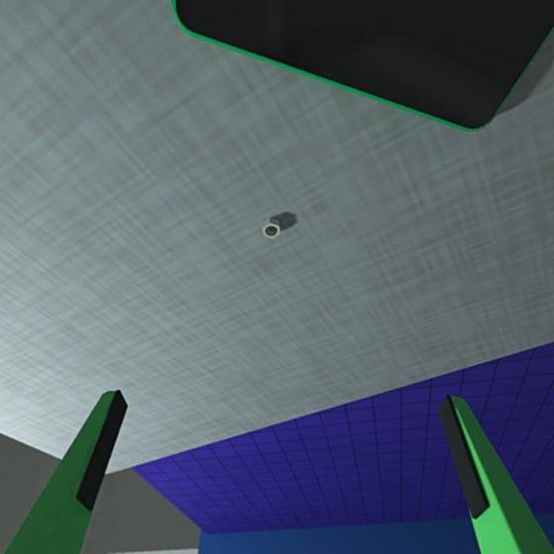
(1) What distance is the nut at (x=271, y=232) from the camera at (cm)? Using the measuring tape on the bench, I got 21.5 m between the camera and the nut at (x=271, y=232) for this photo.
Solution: That 21.5 m doesn't fit this picture. I'd estimate 21.5 cm.
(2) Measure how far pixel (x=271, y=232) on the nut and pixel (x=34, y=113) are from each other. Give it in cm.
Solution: 12.7 cm.
